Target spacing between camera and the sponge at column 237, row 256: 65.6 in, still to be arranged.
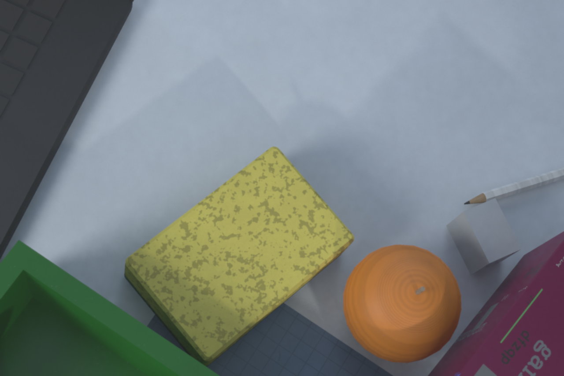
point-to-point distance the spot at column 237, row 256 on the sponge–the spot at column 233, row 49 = 5.9 in
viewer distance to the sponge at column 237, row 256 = 22.7 in
